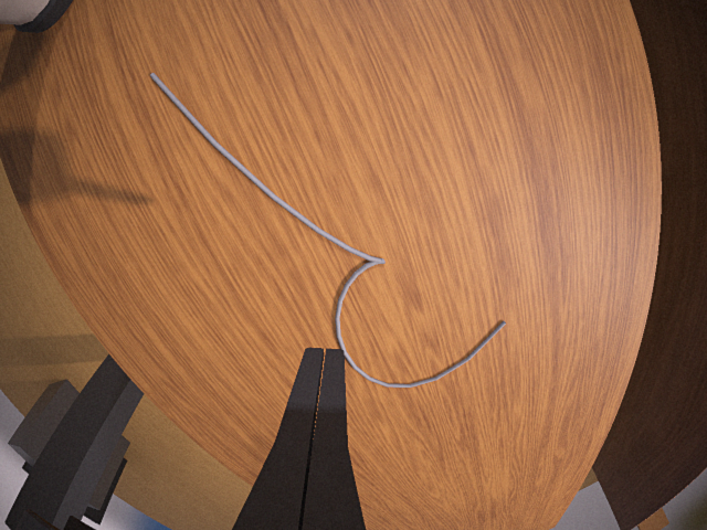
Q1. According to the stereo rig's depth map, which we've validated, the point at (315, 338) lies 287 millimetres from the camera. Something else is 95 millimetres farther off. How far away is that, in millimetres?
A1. Going by the figure you gave, it's 382 millimetres.

